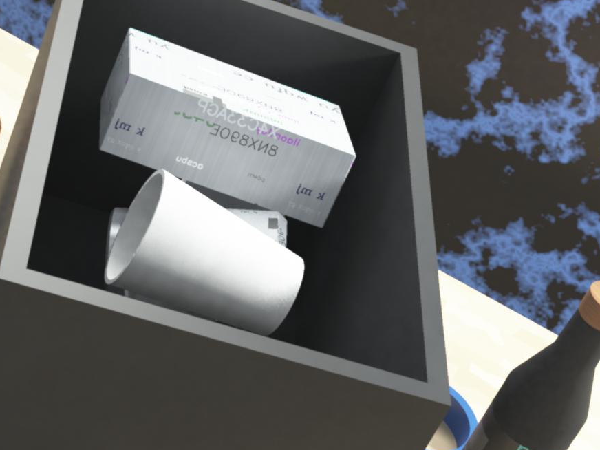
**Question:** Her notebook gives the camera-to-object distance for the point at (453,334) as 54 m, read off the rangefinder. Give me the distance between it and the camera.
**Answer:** 54 m can't be right. It looks like about 53.5 inches.

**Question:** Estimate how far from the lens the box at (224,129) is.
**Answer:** It's about 42.8 inches away.

